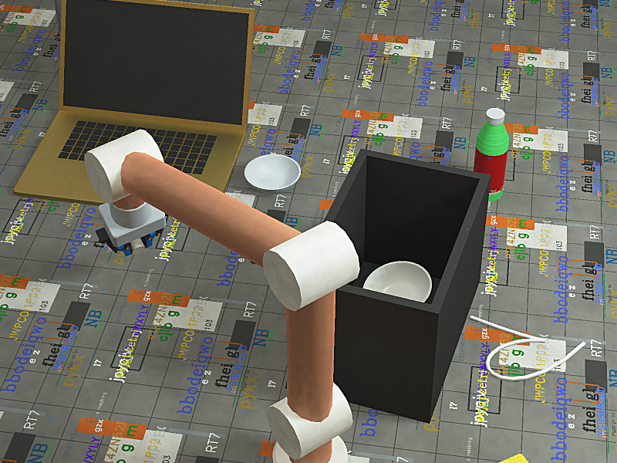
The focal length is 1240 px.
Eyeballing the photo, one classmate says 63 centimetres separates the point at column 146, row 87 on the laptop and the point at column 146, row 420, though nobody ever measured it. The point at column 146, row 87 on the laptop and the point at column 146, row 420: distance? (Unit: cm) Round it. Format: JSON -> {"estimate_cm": 73}
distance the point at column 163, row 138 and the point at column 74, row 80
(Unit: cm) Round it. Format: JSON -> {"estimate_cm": 21}
